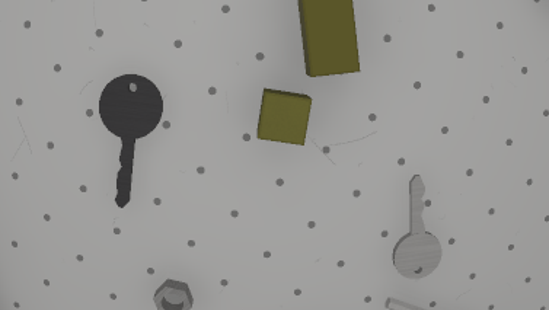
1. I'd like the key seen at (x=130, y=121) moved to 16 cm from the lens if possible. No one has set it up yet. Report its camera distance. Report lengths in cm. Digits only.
21.1
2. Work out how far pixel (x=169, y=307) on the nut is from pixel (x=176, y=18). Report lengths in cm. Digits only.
13.3
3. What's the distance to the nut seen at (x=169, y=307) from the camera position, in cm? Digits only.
23
